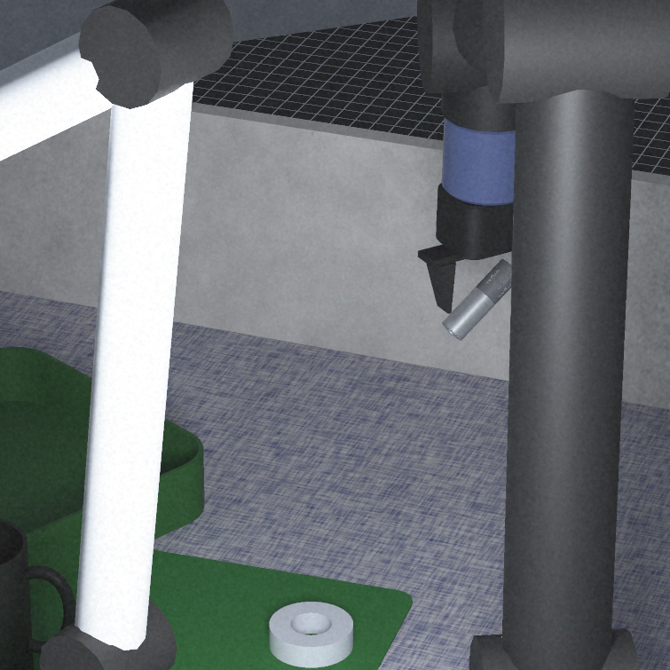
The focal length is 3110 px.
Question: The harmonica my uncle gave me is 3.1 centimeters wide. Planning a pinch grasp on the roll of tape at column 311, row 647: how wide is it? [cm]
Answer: Around 6 centimeters, I'd say.

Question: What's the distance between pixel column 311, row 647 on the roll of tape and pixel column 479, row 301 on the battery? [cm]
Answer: About 30 centimeters apart.

